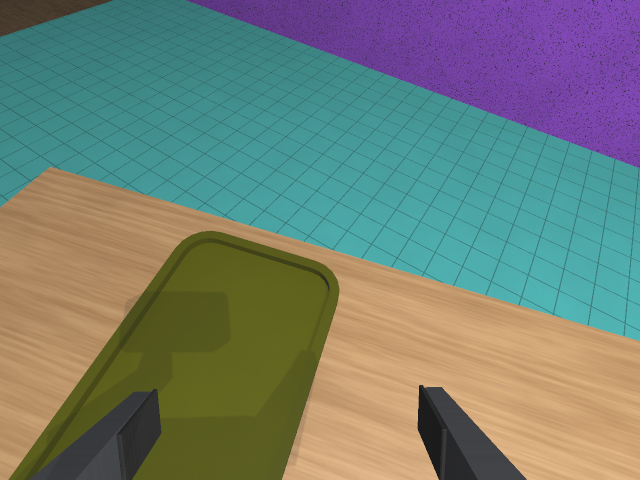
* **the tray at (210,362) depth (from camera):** 23.2cm
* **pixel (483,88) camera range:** 47.4cm
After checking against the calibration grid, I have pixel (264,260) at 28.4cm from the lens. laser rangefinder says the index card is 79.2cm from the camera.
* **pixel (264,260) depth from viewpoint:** 28.4cm
